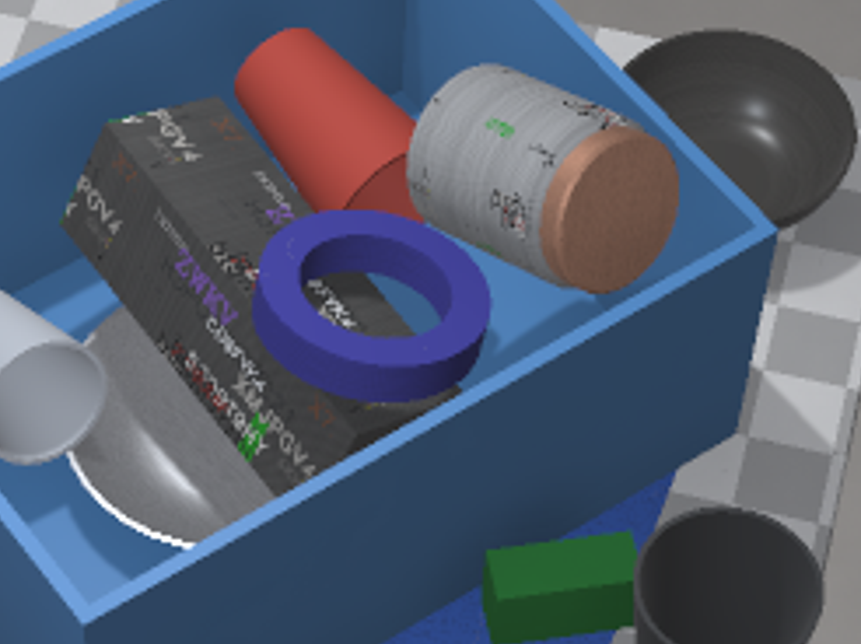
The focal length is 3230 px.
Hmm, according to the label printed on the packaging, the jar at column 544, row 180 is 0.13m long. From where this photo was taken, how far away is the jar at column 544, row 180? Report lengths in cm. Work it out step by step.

Real size = 13.0 cm (from the question)
Edge pixels: (423, 121), (666, 237)
Size in pixels = sqrt((666 - 423)^2 + (237 - 121)^2) = 269 px
Distance from the camera = focal length * real size / size in pixels = 3230 * 13.0 / 269 = 156.1 cm
